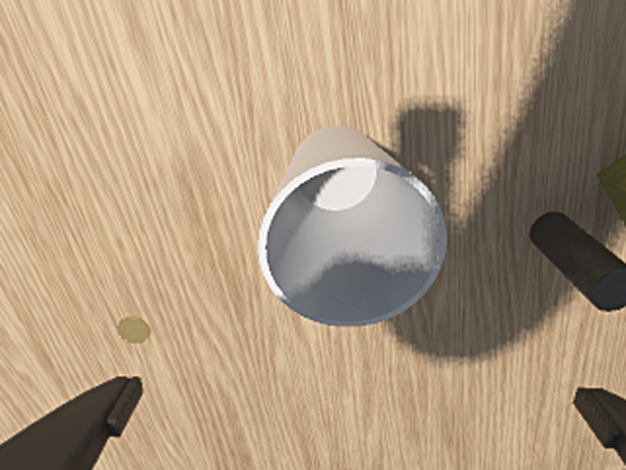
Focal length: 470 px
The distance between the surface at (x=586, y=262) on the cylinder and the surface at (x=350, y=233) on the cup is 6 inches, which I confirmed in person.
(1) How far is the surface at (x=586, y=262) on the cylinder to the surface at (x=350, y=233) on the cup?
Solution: 6 inches
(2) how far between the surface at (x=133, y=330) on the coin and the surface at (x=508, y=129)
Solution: ~13.1 inches
